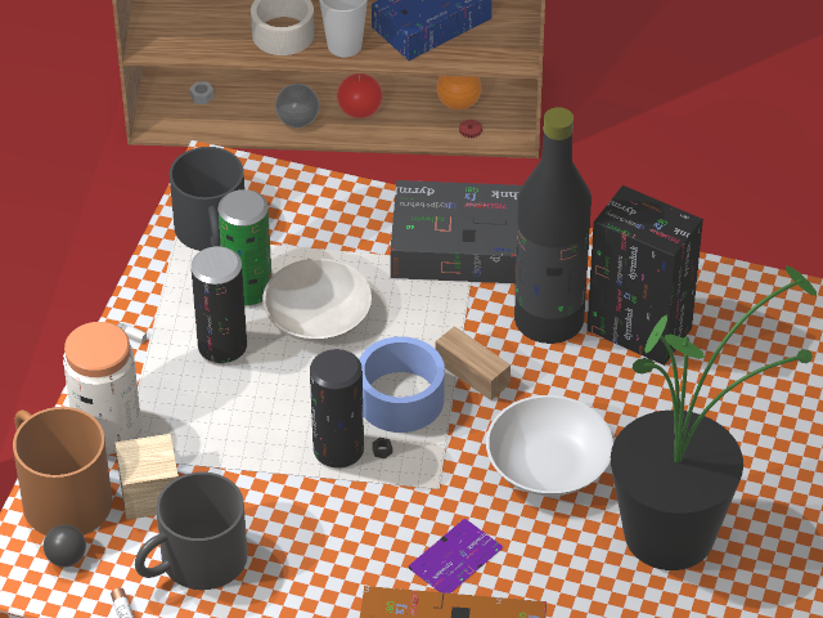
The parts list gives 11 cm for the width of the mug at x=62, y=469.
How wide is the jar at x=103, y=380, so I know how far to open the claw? 9 cm
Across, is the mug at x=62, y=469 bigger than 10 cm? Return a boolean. True
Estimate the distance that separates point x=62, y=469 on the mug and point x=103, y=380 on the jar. 16 cm
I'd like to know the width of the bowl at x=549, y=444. 16 cm
